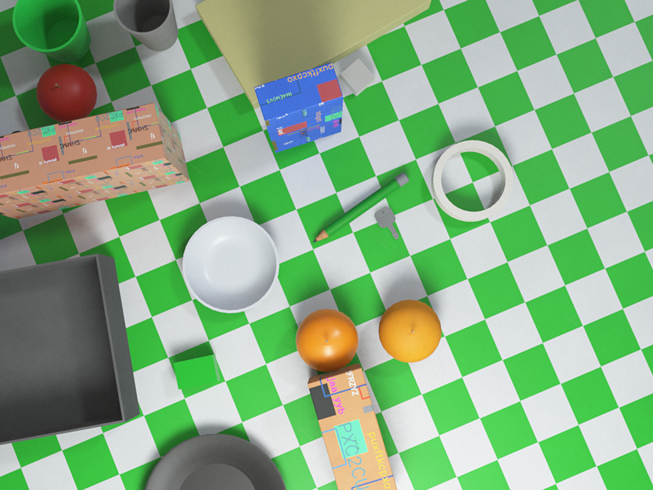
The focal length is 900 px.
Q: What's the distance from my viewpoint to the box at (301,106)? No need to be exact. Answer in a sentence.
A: The box at (301,106) sits about 36 inches away.
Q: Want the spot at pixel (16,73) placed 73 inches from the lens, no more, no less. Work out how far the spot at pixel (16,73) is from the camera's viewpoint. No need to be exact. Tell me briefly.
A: 43 inches from the camera.
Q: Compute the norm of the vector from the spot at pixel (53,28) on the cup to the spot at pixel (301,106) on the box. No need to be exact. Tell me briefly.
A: About 15 inches apart.
